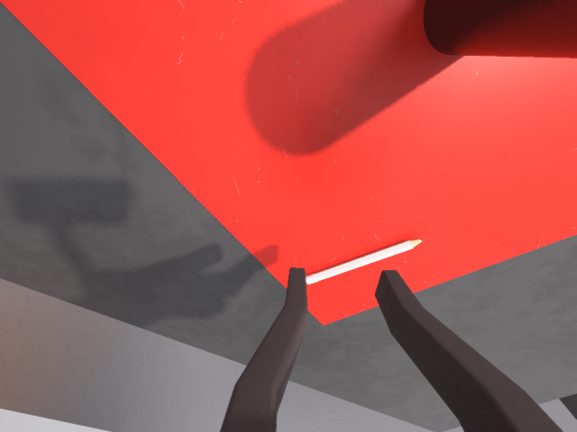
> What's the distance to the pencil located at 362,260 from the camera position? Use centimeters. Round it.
Estimated at 21 cm.
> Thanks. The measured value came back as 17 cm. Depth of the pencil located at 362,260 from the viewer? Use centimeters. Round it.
17 cm.
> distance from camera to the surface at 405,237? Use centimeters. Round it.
16 cm.
